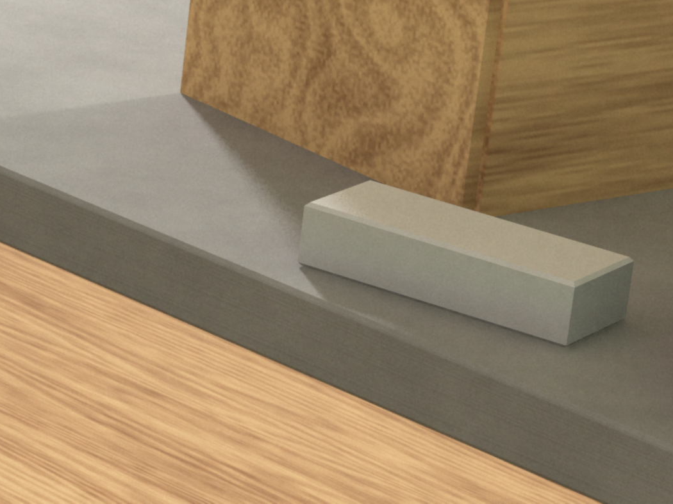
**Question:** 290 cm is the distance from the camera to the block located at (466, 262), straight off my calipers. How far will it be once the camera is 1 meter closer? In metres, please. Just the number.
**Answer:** 1.9

